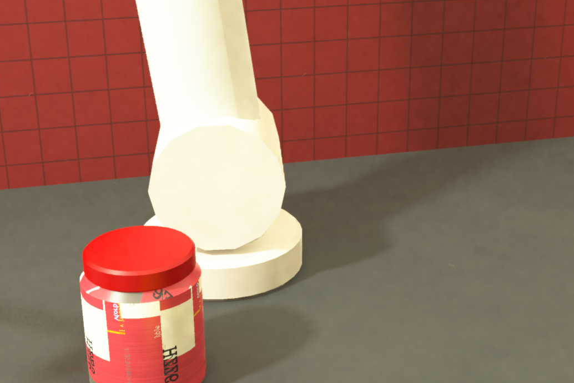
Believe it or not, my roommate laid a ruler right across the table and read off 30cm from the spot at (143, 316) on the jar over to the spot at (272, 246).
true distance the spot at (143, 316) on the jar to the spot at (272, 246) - 30cm
